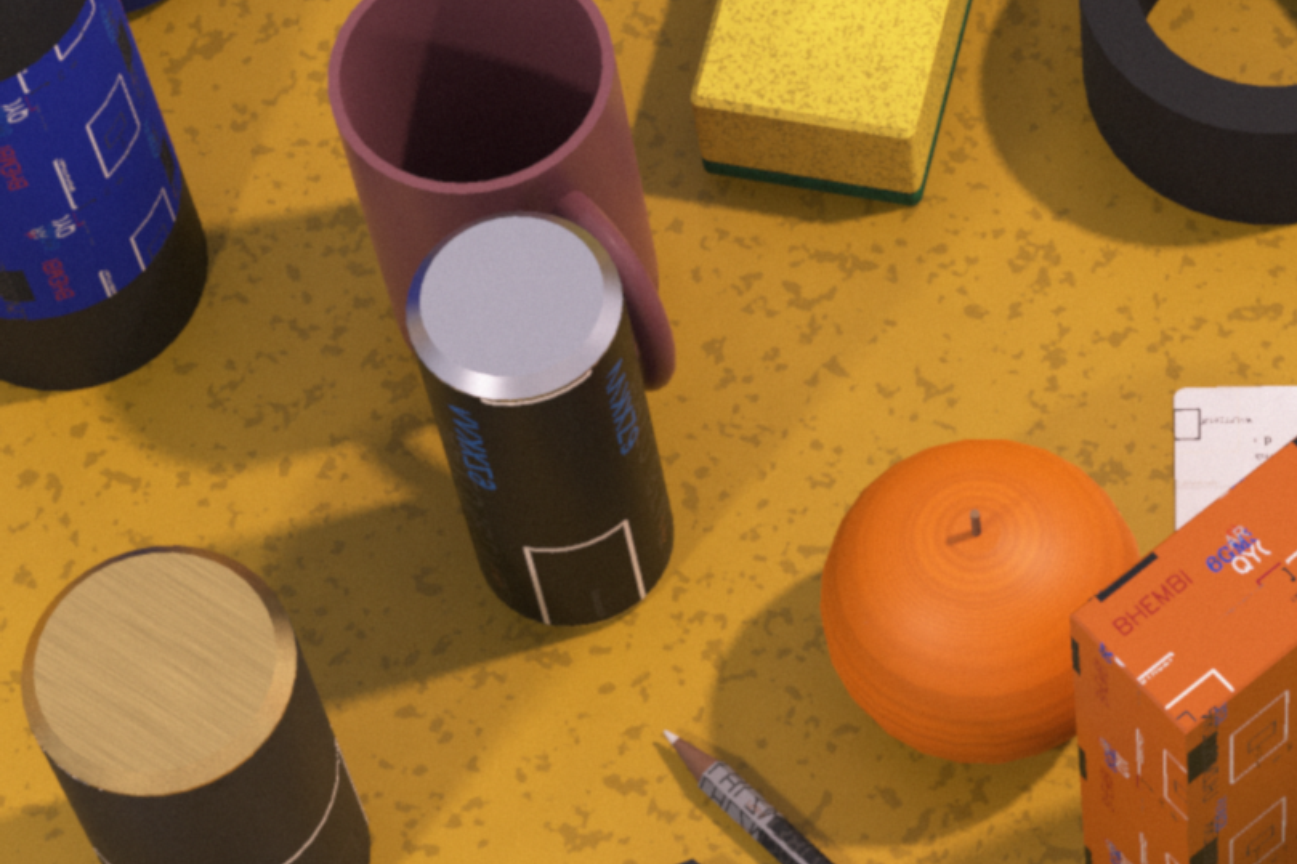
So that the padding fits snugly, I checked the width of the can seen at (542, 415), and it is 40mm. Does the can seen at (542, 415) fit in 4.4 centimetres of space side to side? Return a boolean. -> true
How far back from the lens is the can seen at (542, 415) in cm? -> 92 centimetres
